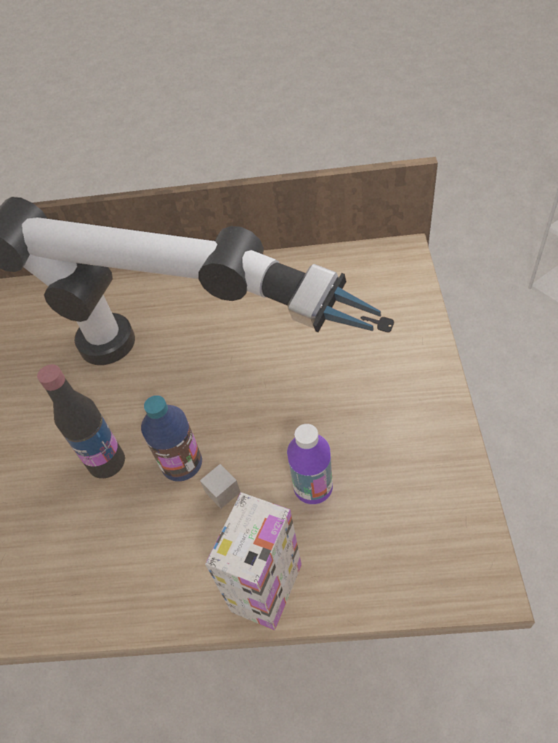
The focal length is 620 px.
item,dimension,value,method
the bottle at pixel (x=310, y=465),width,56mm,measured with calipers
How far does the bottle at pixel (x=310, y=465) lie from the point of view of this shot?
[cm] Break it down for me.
Actual span = 5.6 cm (as stated)
Opposite edges: (290, 467), (331, 460)
Span in pixels = √((331 - 290)² + (467 - 460)²) = 42 px
Distance from the camera = focal length · actual span / span in pixels = 620 · 5.6 / 42 = 82.7 cm
